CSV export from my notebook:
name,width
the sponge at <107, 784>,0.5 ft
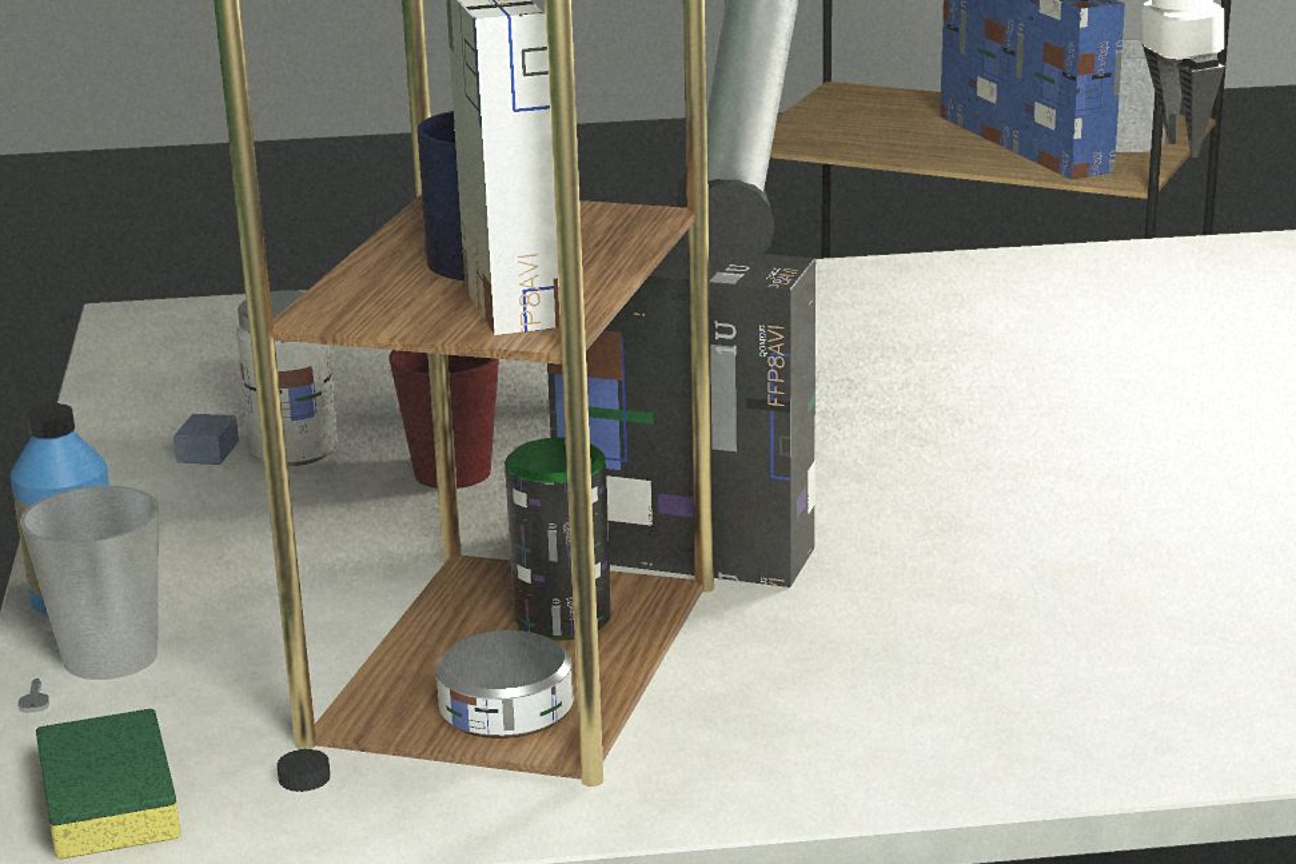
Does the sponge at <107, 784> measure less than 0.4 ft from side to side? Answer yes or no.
No.
